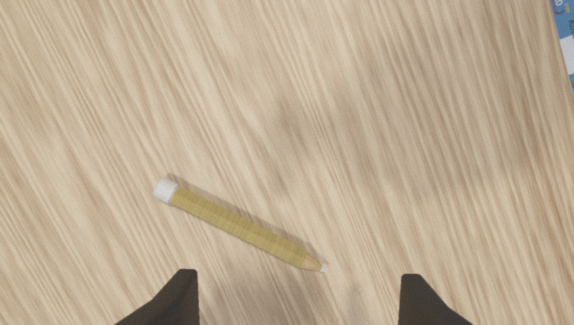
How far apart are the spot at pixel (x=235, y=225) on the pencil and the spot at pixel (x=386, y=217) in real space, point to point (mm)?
76

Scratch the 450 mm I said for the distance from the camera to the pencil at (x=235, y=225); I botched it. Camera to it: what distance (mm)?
186

